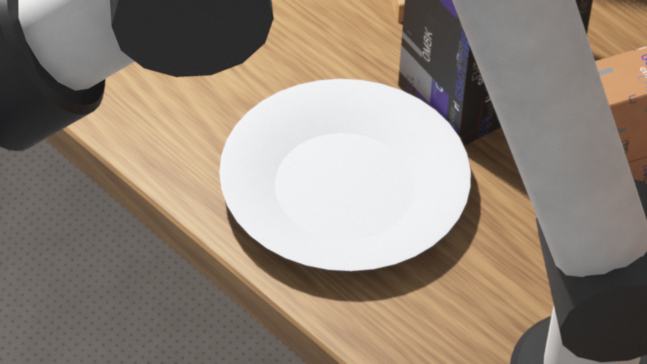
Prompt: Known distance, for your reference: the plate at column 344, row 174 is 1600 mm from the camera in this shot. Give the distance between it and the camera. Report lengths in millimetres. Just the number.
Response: 1600

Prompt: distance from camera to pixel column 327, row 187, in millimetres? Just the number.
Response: 1592

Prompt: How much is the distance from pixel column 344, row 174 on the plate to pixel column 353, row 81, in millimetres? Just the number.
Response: 82

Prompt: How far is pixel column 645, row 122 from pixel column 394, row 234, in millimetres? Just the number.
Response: 199

